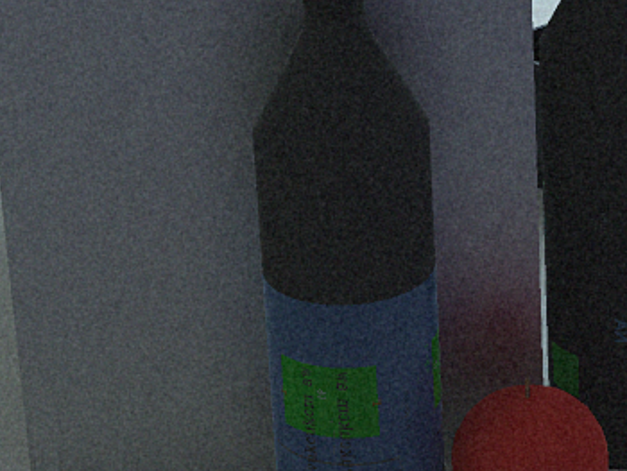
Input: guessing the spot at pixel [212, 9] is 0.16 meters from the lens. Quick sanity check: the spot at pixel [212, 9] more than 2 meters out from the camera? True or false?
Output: False
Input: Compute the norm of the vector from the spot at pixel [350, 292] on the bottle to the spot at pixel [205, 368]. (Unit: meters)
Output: 0.16 meters
